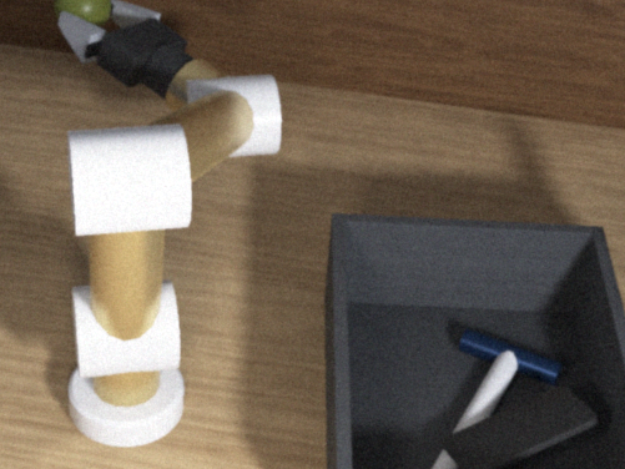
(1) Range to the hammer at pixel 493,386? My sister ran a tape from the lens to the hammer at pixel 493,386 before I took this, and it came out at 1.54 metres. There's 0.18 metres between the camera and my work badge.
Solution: 1.54 metres
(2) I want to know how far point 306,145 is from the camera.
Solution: 1.91 metres
